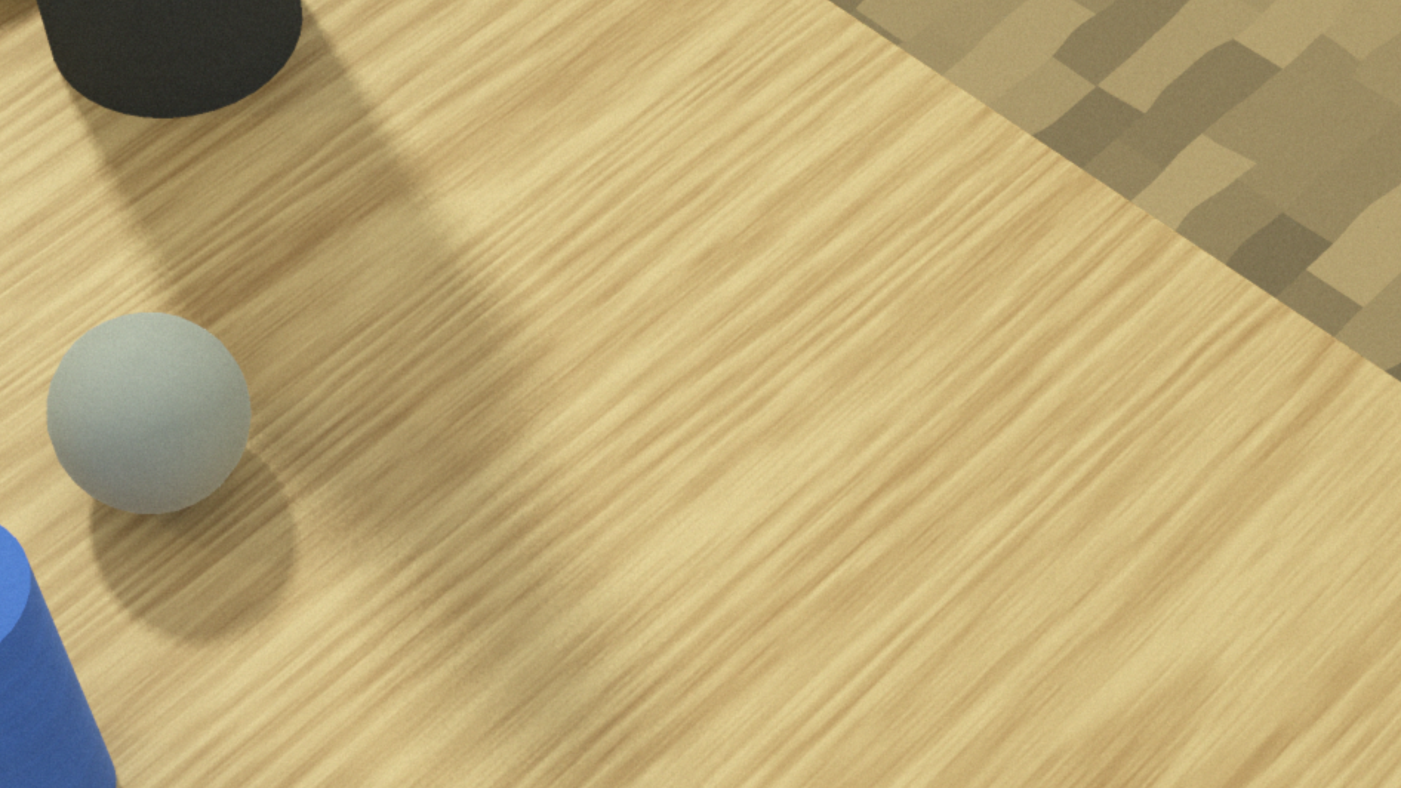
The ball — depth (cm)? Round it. 41 cm
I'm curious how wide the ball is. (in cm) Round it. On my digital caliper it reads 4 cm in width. 4 cm
